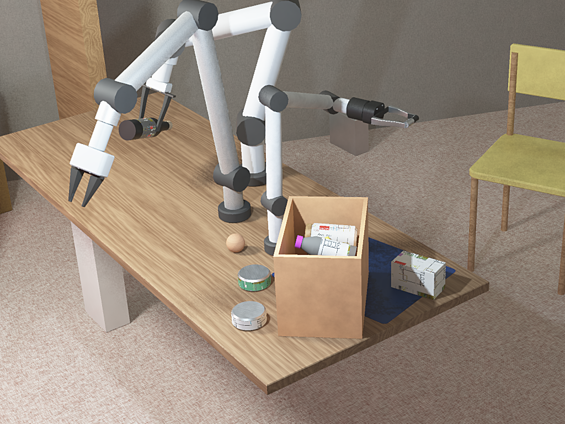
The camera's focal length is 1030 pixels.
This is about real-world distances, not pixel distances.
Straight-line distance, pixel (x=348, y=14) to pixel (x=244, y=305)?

9.9 feet

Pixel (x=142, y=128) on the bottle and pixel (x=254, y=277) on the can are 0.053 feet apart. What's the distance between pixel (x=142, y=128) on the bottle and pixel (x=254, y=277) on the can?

About 2.2 feet, going by the photo. Is 0.053 feet a typo?

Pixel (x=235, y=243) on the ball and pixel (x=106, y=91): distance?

1.8 feet

